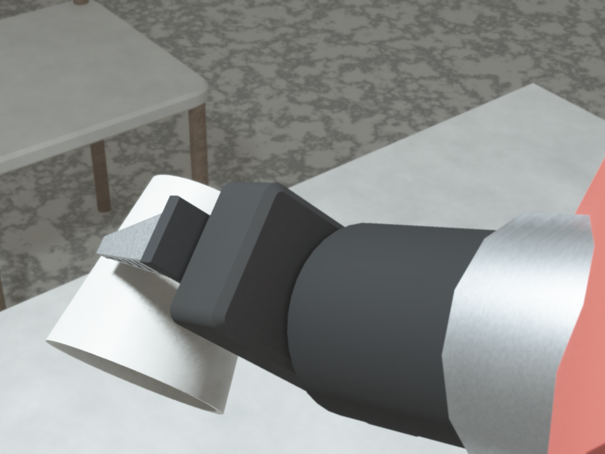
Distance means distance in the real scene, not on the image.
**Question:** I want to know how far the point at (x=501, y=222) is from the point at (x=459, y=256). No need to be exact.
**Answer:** Around 78 cm, point to point.

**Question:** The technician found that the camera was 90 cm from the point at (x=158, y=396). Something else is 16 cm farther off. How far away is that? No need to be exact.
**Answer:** That comes to 106 cm.

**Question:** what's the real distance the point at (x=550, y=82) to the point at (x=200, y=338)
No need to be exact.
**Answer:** It comes to 254 cm.

